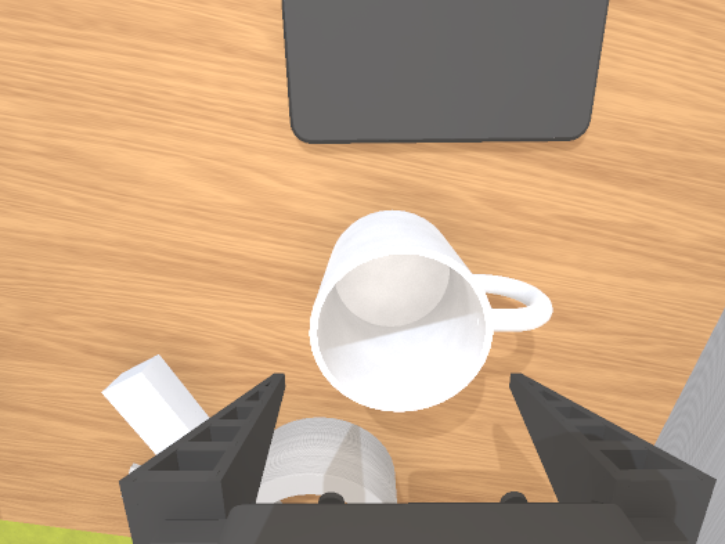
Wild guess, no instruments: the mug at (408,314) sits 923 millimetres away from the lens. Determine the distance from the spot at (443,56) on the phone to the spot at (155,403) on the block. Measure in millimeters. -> 250
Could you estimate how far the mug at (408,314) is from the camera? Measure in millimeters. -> 236
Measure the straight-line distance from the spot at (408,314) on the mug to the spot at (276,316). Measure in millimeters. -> 81
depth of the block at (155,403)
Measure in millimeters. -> 240
